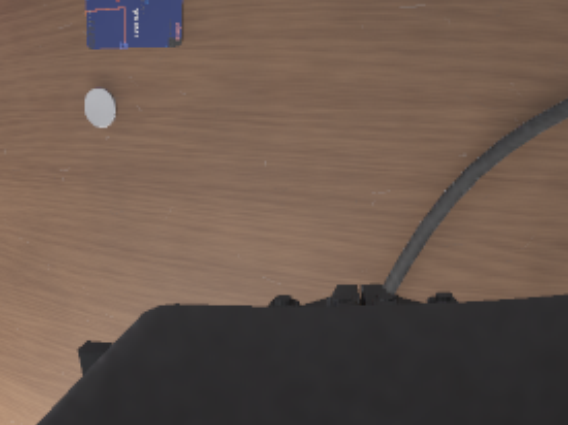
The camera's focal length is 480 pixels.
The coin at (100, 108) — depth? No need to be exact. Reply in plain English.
The coin at (100, 108) sits about 22 centimetres away.
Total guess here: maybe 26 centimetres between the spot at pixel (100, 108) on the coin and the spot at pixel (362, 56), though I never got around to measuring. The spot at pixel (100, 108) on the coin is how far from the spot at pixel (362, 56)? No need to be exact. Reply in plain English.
Just about 13 centimetres.
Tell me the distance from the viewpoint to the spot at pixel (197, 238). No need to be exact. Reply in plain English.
The depth is 23 centimetres.
